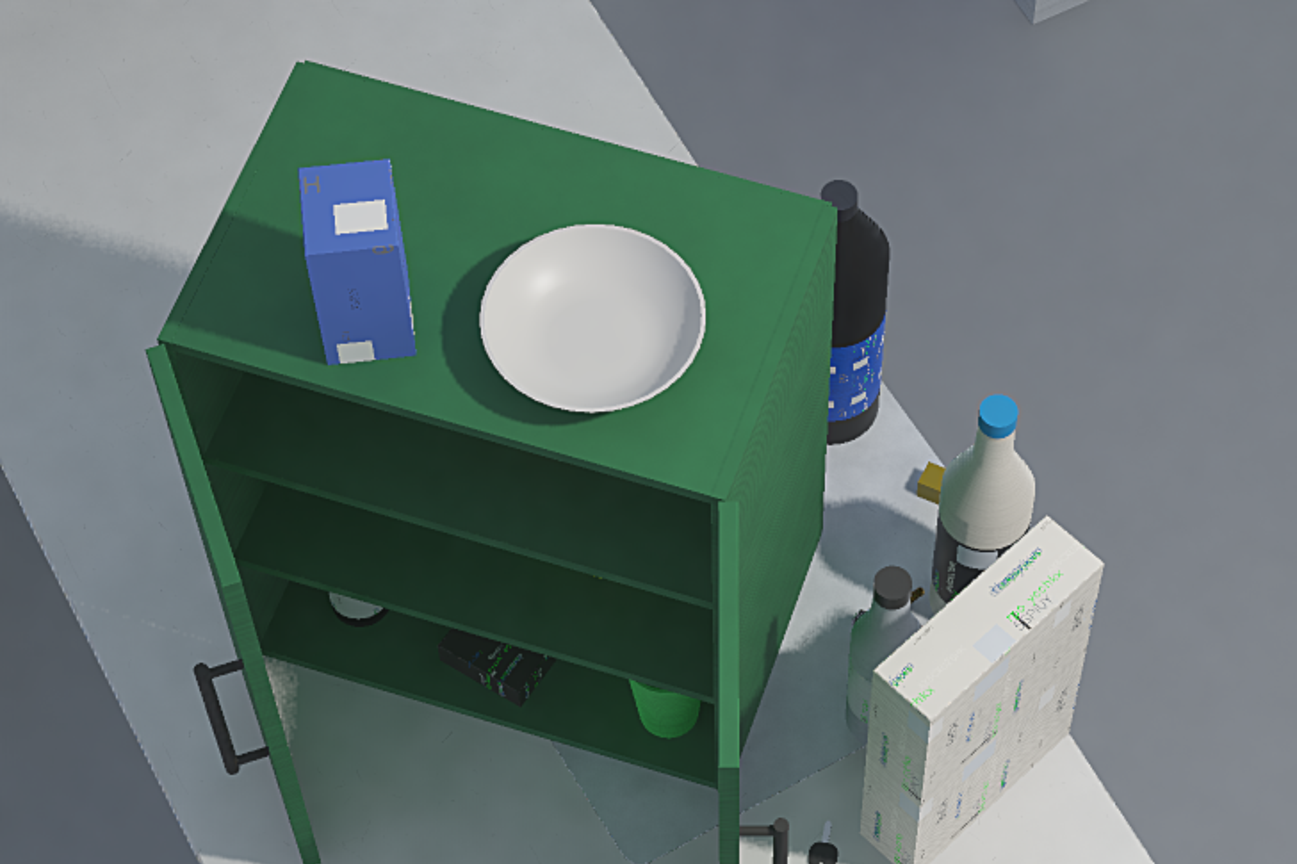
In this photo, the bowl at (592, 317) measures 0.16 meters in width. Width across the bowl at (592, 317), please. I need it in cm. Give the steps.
Physical size: about 16.0 cm (your figure)
No estimate is needed, so the answer is 16.0 cm.
